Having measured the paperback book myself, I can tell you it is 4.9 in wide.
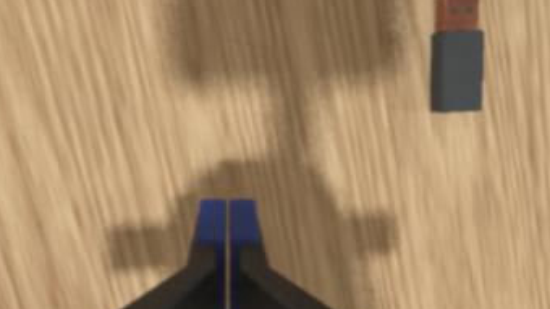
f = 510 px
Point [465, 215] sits 7.3 in from the camera.
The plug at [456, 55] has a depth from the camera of 6.6 in.
